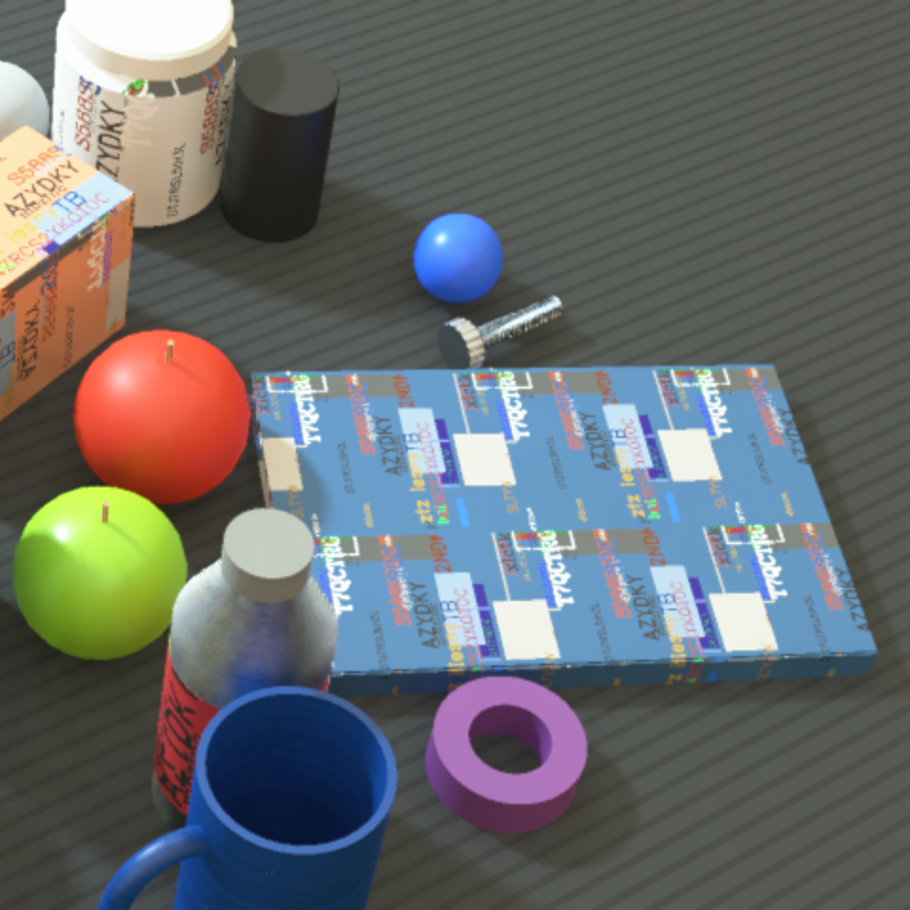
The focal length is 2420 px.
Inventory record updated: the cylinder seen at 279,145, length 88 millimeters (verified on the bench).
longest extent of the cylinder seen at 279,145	88 millimeters
